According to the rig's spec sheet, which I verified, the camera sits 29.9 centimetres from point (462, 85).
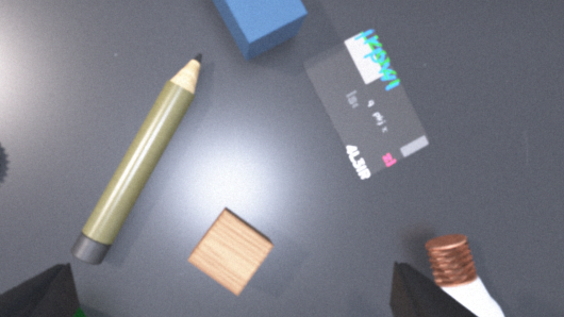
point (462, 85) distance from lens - 29.9 centimetres.
